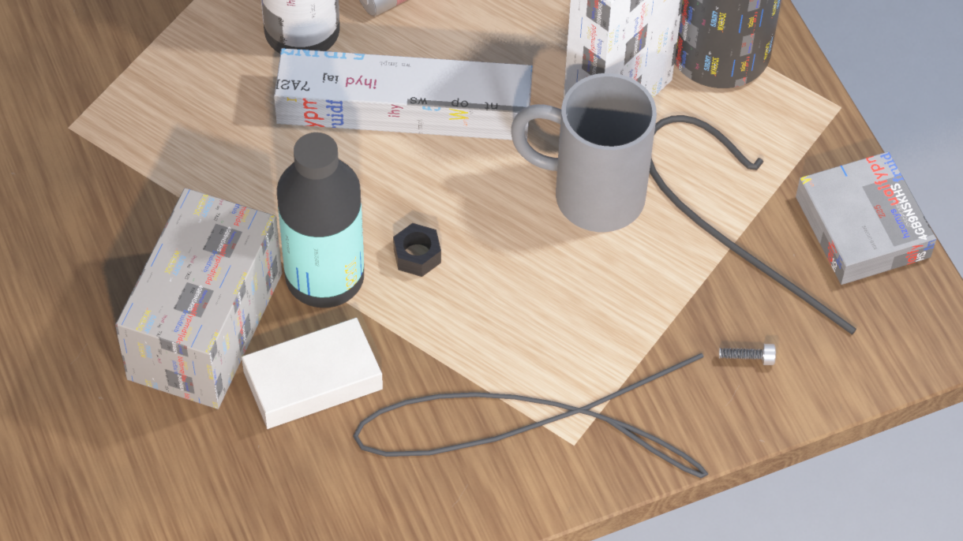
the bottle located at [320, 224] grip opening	0.06 m
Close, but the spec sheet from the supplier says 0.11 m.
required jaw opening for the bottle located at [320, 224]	0.11 m
